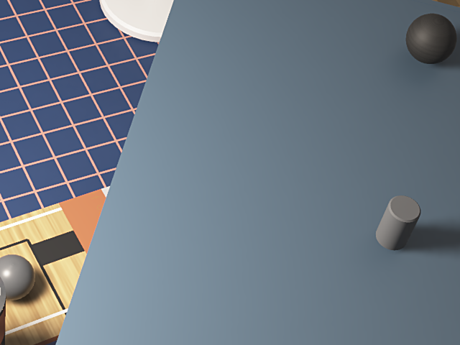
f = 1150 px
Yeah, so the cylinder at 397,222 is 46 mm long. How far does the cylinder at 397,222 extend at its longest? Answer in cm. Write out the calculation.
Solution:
Physical size ≈ 4.6 cm (your figure)
So the length is 4.6 cm.
